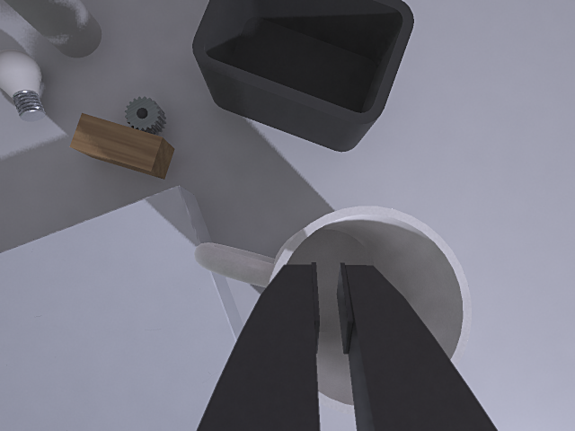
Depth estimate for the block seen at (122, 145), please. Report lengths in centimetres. It's roughly 21.6 cm from the lens.
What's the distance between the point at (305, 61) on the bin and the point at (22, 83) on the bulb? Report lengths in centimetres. ~17.4 cm
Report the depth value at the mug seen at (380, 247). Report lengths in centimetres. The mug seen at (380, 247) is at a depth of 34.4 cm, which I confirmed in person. I'll go with the given 34.4 cm.
